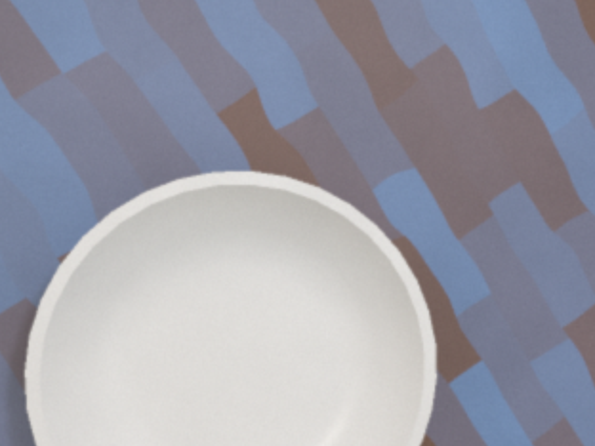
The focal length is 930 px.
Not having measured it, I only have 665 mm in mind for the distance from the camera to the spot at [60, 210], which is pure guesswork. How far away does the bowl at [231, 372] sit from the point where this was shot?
The distance from the camera to the bowl at [231, 372] is 231 mm.
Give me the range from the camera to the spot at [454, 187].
The range from the camera to the spot at [454, 187] is 243 mm.
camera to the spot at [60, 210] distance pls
In camera coordinates, the spot at [60, 210] has a depth of 229 mm.
